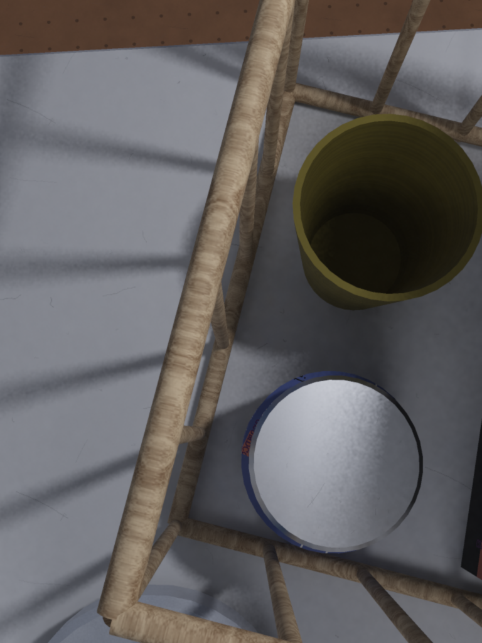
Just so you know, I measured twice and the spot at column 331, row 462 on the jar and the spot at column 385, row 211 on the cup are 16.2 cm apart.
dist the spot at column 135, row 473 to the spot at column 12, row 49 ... 114.6 cm.
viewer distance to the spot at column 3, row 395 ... 46.5 cm.
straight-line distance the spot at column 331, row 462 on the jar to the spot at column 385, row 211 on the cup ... 16.2 cm.
